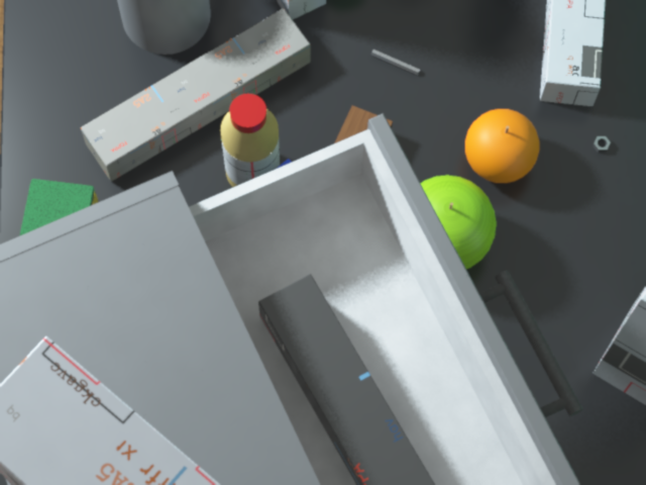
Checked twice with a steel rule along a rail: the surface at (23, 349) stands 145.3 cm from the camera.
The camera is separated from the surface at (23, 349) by 145.3 cm.
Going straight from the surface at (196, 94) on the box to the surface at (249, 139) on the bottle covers 15.4 cm.
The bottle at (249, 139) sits 178.3 cm from the camera.
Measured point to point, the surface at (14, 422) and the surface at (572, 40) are 110.8 cm apart.
